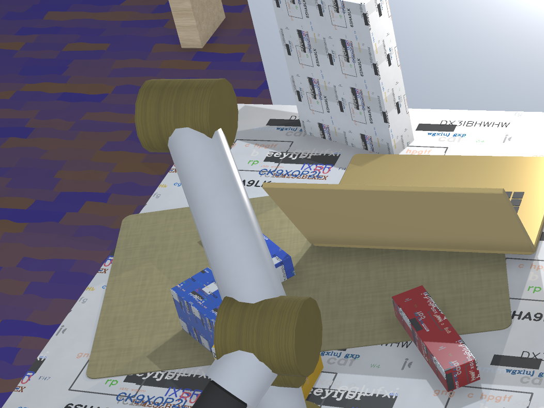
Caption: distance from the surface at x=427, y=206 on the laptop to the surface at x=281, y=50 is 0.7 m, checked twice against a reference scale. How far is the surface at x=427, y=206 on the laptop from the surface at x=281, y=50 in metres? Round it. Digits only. 0.7
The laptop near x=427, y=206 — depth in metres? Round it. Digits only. 1.7
